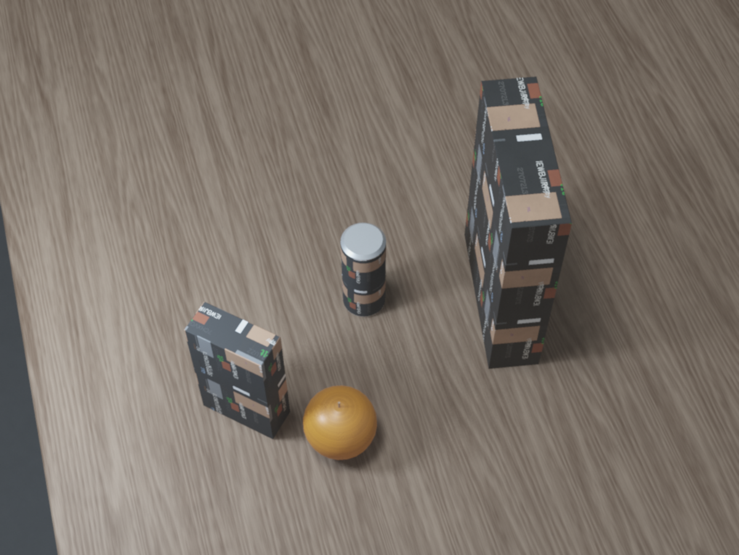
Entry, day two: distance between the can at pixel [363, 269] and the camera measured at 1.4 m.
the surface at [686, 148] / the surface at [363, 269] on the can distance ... 0.53 m
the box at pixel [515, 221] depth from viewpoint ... 1.21 m
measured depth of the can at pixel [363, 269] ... 1.4 m
